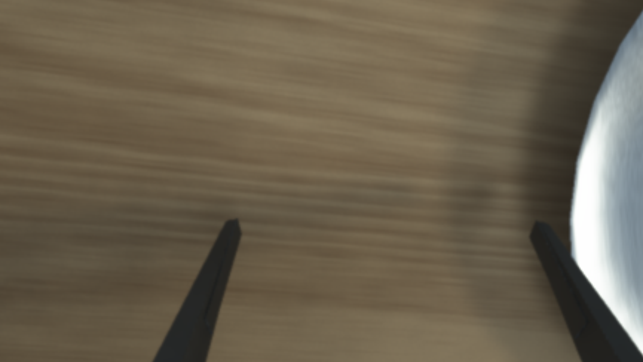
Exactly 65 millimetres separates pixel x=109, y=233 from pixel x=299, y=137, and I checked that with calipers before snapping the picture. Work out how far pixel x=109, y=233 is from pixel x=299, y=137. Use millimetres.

65 millimetres

